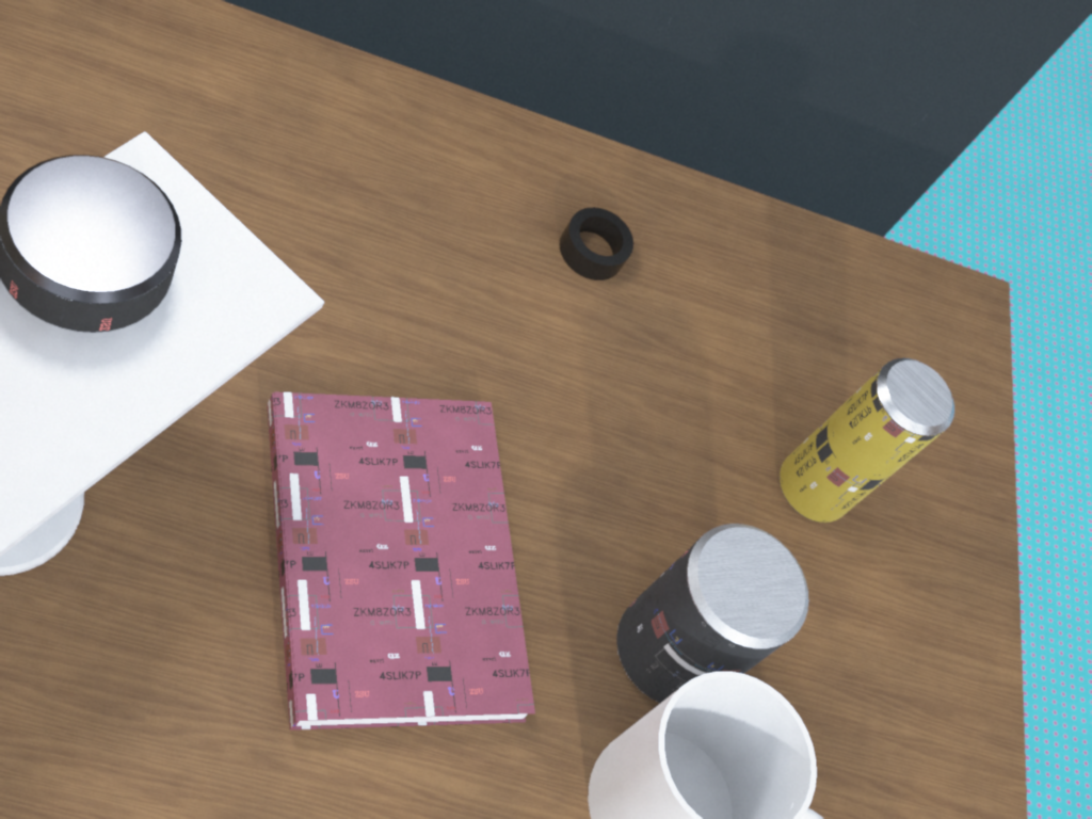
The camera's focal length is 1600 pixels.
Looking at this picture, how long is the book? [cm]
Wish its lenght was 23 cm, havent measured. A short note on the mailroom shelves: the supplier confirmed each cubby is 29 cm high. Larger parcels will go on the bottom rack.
19.9 cm
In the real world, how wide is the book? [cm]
13.8 cm
